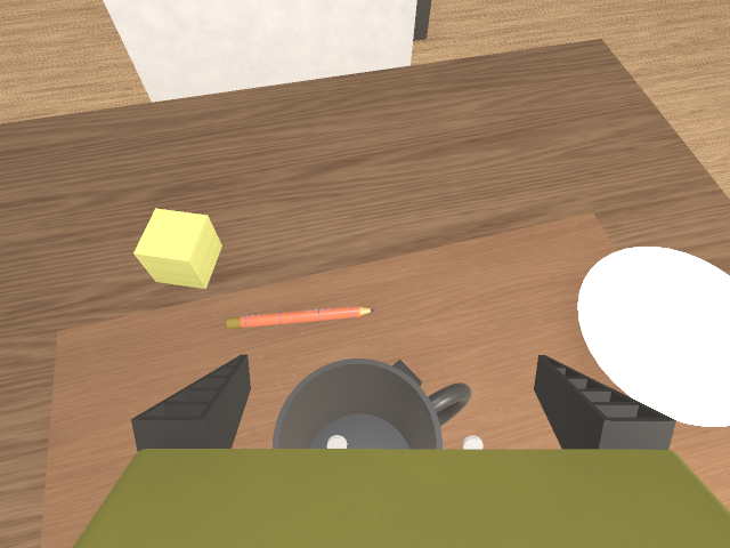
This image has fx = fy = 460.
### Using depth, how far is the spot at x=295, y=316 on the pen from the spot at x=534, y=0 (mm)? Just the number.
2415

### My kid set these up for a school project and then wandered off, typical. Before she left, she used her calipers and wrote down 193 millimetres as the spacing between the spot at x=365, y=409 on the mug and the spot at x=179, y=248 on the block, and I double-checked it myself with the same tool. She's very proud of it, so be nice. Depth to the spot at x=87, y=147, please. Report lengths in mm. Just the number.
485

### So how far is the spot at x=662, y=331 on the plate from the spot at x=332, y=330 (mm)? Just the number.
269

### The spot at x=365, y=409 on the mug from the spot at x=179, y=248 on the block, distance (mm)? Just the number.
193

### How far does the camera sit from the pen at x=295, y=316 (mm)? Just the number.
375

